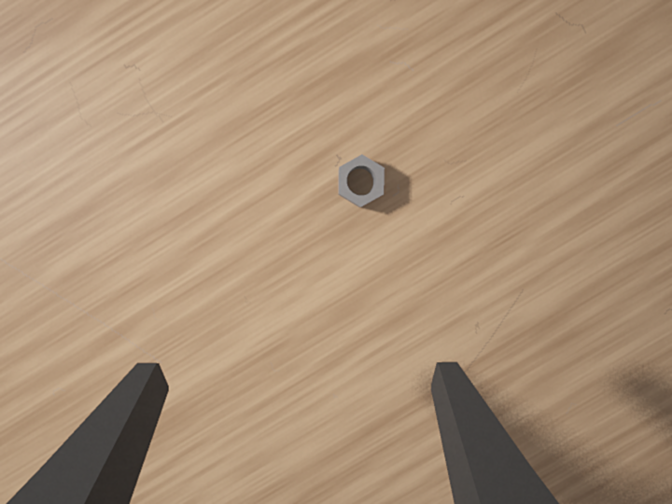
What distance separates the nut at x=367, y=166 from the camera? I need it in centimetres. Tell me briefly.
Depth: 16.3cm.
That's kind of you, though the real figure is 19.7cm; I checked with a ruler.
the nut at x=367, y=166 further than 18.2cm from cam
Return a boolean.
True
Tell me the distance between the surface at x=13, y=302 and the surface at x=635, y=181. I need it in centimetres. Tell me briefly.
It comes to 35.1cm.
